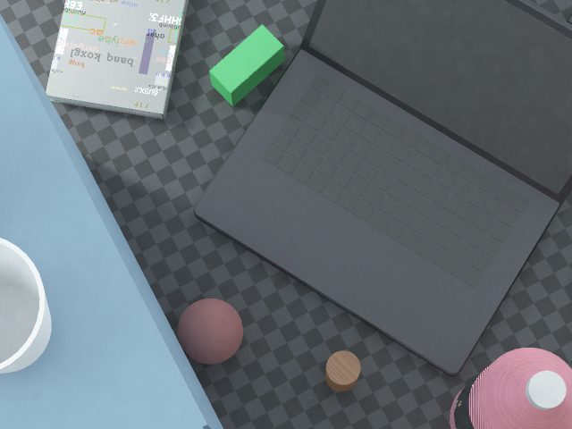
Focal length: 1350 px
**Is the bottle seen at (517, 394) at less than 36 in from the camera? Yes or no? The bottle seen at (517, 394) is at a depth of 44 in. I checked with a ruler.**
No

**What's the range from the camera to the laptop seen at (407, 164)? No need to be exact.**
57 in

